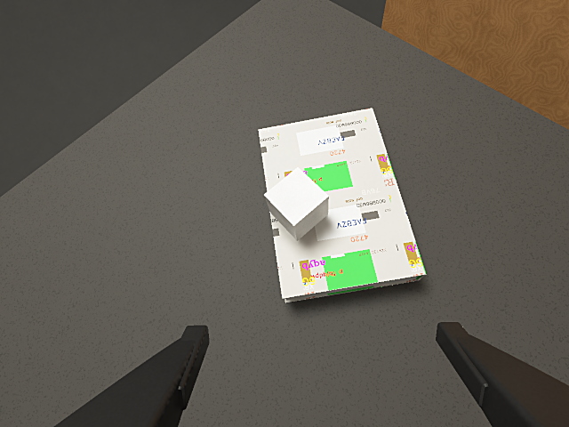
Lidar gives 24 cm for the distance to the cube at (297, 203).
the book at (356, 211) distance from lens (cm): 26.9
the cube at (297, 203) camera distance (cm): 24
